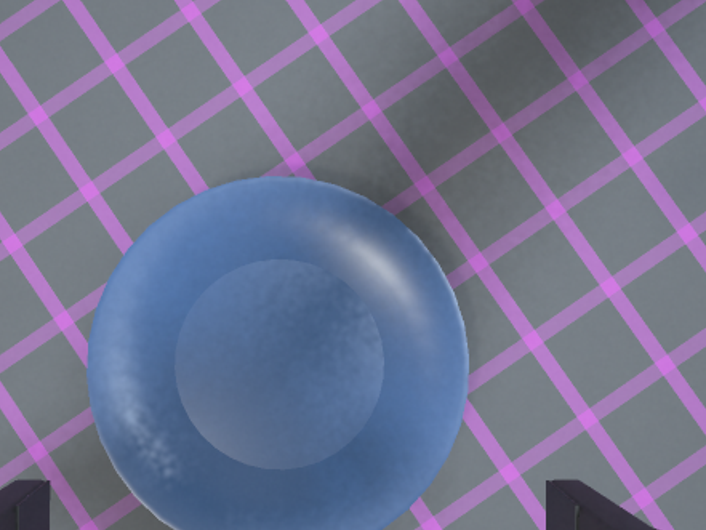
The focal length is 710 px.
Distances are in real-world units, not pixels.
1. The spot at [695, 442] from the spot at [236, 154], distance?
274 millimeters
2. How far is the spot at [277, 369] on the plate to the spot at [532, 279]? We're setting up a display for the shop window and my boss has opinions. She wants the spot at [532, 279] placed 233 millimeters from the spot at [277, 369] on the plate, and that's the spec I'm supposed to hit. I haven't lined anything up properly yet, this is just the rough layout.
137 millimeters
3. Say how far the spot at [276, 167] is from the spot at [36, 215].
126 millimeters
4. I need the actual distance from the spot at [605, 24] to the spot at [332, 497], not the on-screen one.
277 millimeters
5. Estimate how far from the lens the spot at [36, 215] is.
358 millimeters
